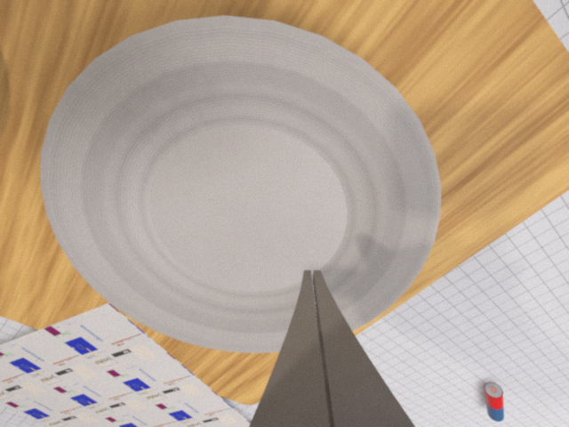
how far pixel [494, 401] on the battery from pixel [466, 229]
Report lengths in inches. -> 8 in or so.
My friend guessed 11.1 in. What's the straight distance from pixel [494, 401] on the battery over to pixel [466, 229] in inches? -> Roughly 8 in.
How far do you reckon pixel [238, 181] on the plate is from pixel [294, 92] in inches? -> Looks like 2.2 in.
